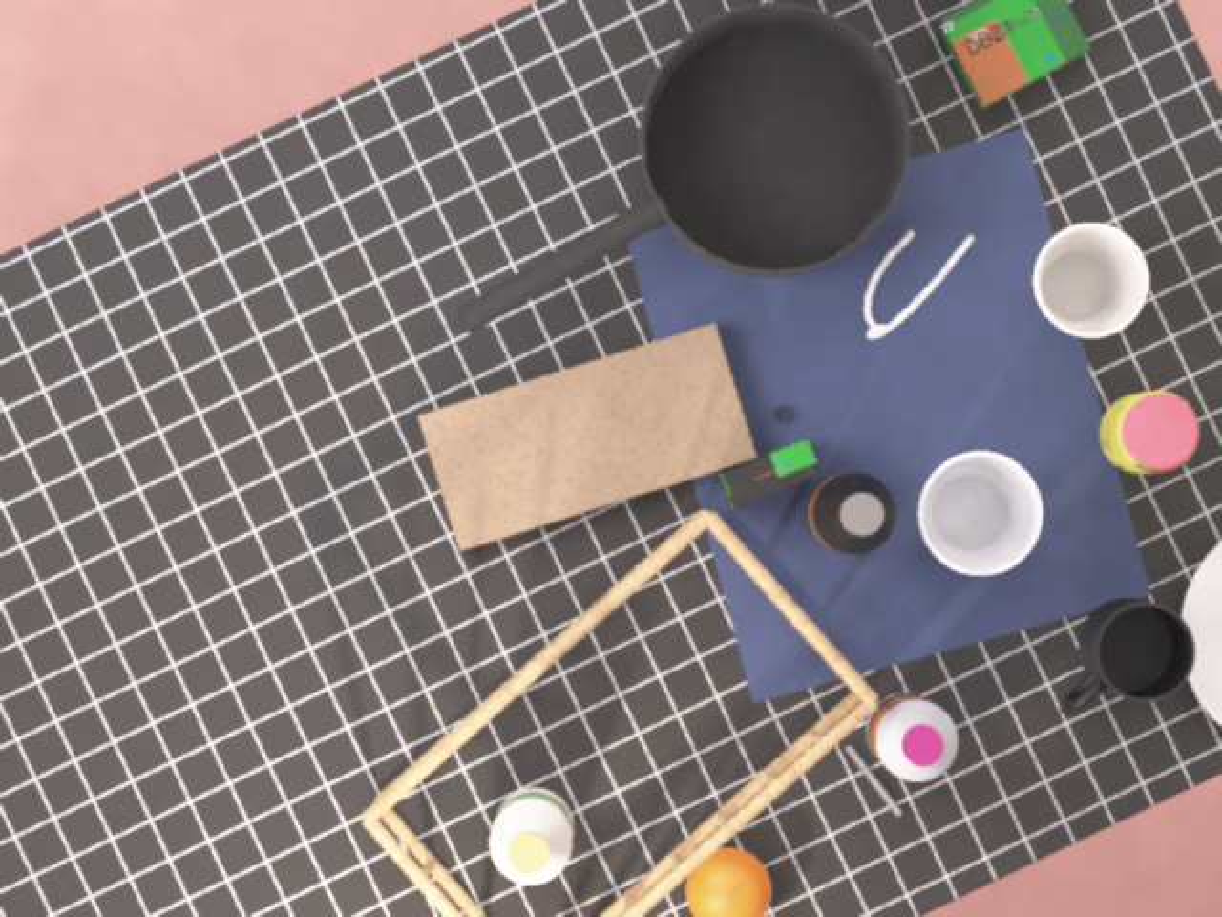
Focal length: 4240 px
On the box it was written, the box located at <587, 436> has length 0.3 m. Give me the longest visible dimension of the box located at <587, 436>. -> 0.3 m.
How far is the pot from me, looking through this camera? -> 4.15 m.
